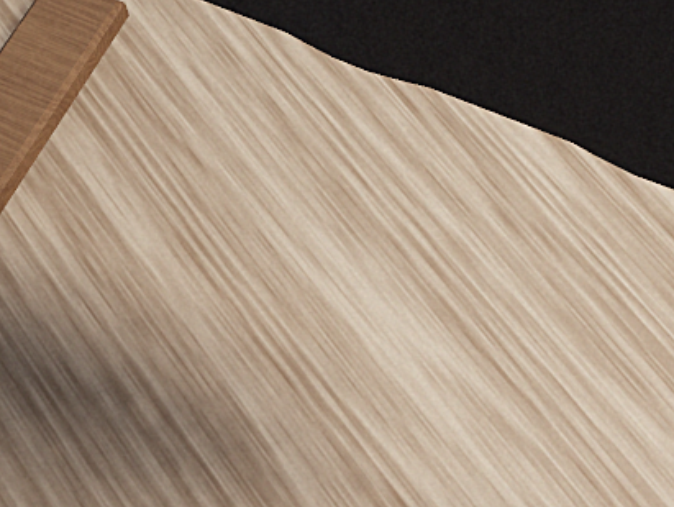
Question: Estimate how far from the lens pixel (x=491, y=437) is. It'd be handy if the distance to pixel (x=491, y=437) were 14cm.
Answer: 40cm.

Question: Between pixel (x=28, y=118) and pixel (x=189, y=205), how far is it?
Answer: 6cm.

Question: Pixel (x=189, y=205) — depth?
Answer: 44cm.

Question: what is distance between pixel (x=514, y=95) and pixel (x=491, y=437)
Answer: 20cm.

